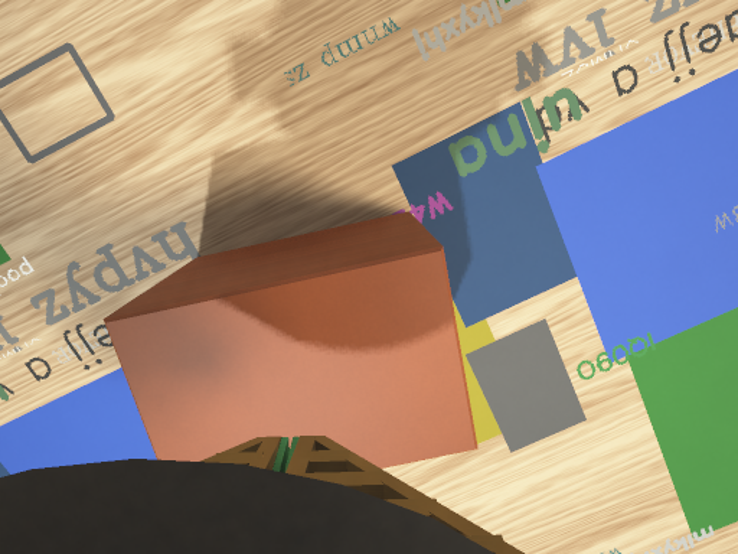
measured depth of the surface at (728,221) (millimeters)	185
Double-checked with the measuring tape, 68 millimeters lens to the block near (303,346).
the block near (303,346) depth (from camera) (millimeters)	68
